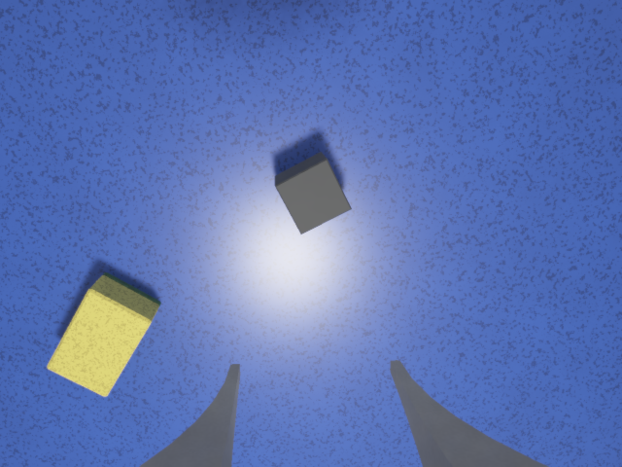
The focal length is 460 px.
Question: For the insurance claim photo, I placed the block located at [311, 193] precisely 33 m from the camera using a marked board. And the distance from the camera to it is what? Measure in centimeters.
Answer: About 33.4 centimeters, going by the photo. Is 33 m a typo?

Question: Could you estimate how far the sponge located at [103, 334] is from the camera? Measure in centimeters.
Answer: roughly 35.8 centimeters

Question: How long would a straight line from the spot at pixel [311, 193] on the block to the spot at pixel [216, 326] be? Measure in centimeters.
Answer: roughly 15.9 centimeters

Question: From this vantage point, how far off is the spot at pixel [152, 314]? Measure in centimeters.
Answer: roughly 36.8 centimeters

